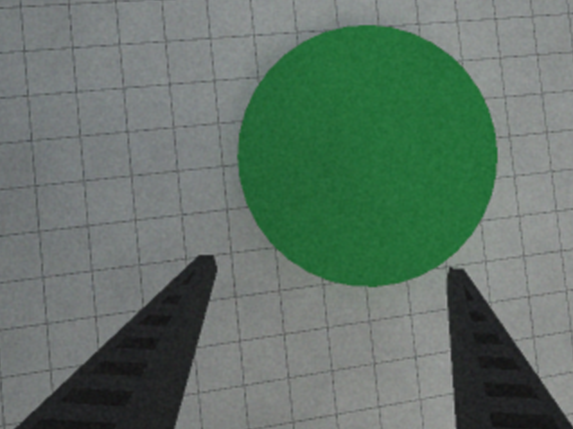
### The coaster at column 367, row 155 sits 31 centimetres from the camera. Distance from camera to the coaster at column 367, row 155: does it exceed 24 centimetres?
yep

